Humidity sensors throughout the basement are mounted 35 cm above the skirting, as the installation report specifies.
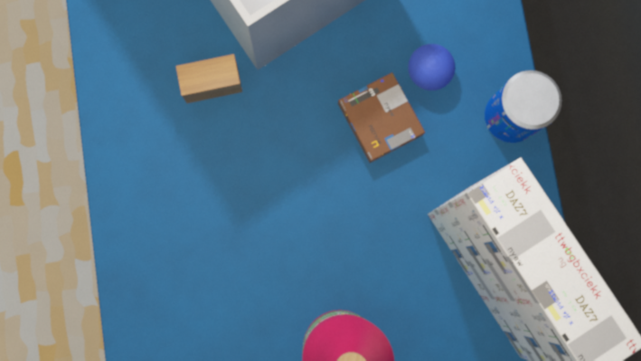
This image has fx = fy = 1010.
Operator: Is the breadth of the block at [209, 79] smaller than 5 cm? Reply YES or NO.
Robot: NO
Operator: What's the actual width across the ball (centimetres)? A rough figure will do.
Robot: roughly 6 cm
